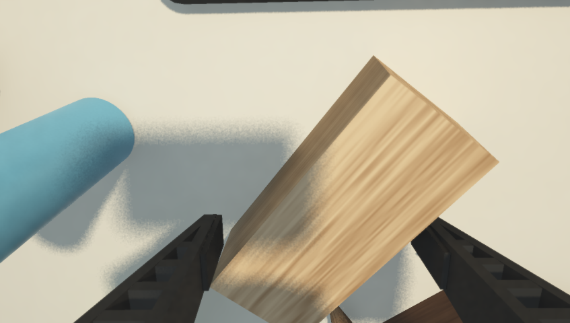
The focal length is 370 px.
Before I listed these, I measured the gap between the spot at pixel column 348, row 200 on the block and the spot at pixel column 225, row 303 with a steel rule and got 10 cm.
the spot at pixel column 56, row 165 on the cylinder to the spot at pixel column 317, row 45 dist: 9 cm
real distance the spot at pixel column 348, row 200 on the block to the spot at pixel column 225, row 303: 10 cm
